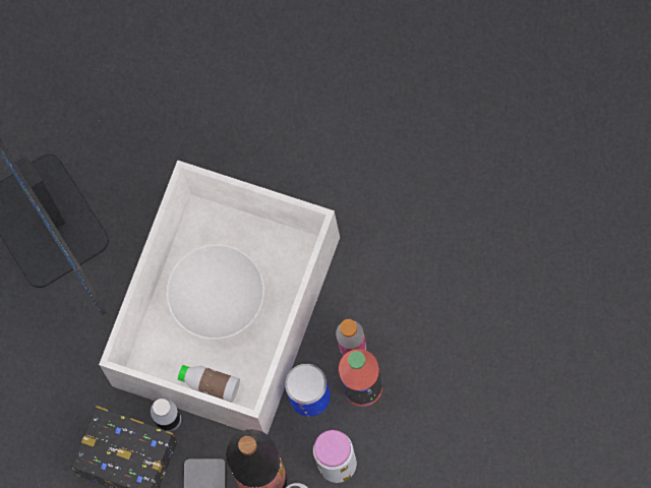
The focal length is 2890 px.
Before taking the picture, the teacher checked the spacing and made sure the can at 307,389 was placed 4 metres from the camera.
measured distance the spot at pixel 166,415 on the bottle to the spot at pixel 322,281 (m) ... 0.31
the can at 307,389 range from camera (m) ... 4
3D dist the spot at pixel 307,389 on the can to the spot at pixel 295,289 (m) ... 0.19
